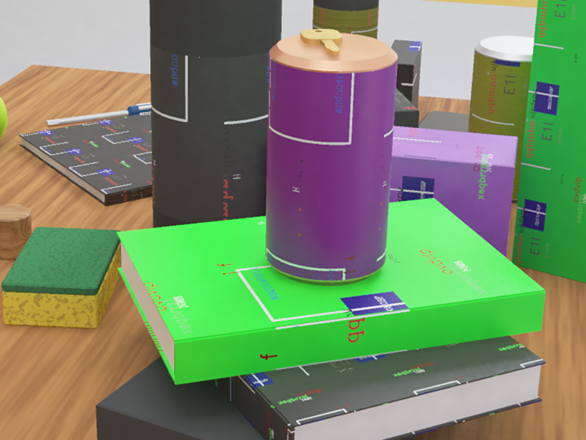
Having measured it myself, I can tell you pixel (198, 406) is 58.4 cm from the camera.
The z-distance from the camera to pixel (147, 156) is 97.1 cm.
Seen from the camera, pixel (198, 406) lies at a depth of 58.4 cm.
